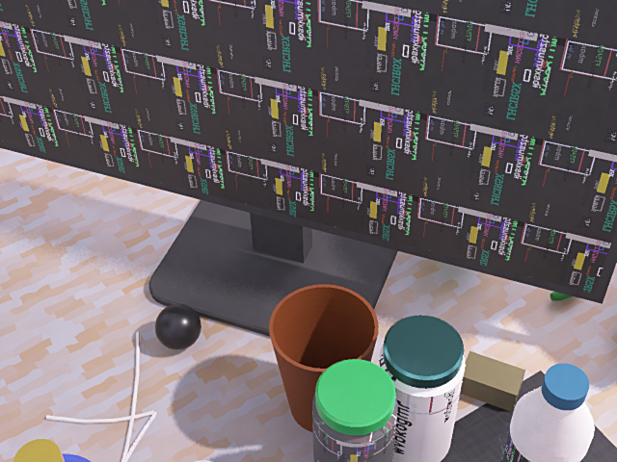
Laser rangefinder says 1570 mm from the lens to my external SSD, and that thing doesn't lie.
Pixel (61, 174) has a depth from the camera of 1019 mm.
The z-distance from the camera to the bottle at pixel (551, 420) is 625 mm.
